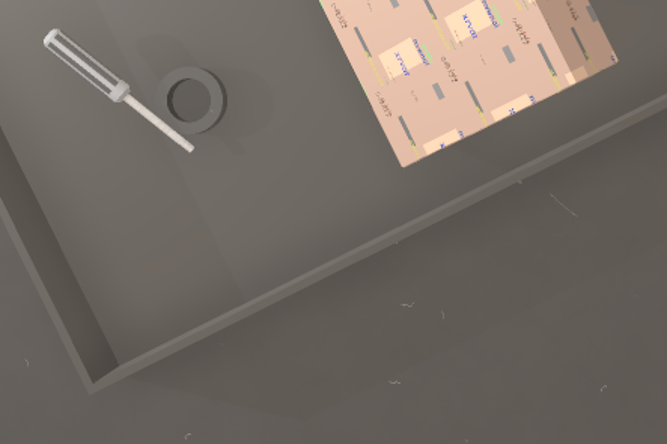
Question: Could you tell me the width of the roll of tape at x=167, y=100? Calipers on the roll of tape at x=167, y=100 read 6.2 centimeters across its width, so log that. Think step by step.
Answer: Real size ≈ 6.2 cm (given)
No estimate is needed, so the answer is 6.2 cm.
